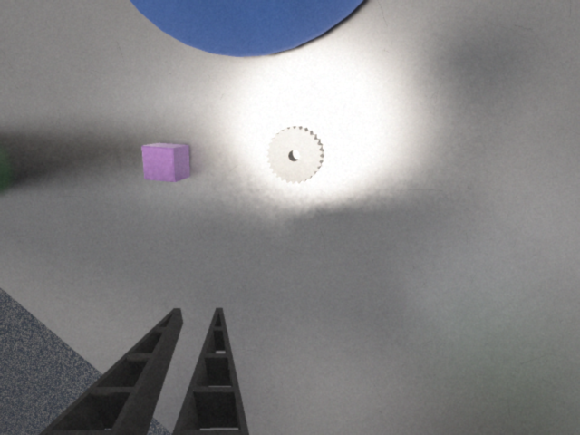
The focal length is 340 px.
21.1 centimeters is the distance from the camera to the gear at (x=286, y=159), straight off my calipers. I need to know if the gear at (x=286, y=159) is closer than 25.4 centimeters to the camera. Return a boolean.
true
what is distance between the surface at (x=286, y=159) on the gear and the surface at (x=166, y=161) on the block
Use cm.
7.8 centimeters
